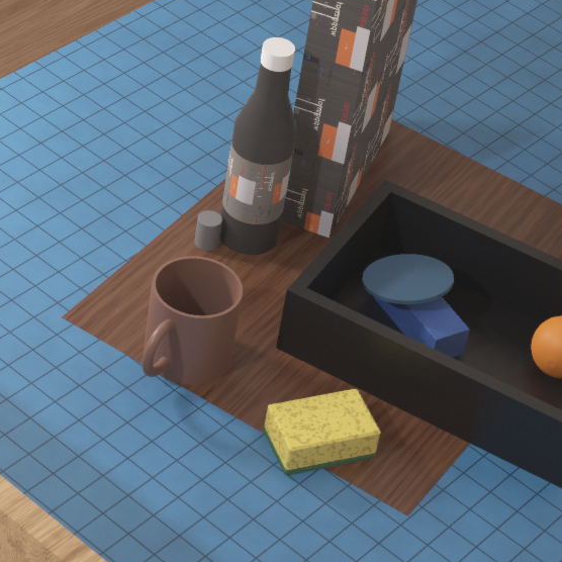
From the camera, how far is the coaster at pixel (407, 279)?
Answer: About 1.96 m from the camera.
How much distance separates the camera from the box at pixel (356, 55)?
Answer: That's 1.92 m.
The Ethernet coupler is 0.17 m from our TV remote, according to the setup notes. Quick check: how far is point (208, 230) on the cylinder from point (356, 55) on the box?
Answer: About 0.23 m, straight-line.
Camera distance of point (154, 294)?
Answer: Looks like 1.85 m.
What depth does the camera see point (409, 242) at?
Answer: Depth: 2.04 m.
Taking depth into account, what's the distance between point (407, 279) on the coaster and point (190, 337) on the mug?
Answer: Around 0.24 m, point to point.
